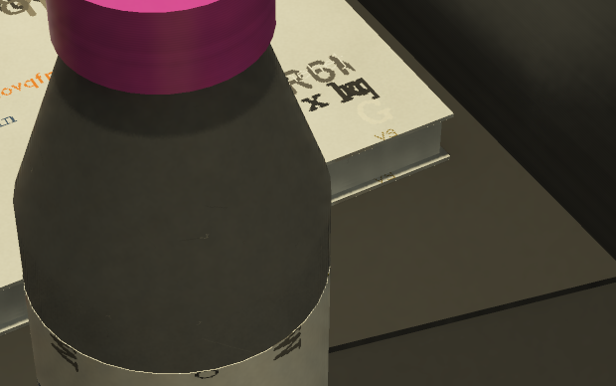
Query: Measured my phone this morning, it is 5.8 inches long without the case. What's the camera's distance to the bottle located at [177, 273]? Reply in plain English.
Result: About 10 inches.
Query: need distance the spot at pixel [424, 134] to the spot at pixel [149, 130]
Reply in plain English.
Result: Approximately 6.9 inches.
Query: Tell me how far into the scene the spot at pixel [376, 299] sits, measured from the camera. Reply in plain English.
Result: The depth is 15.4 inches.
